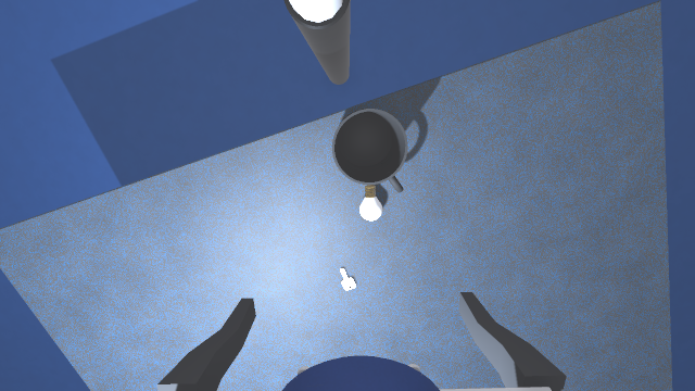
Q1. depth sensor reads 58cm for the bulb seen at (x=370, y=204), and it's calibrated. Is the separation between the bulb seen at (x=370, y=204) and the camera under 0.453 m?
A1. No

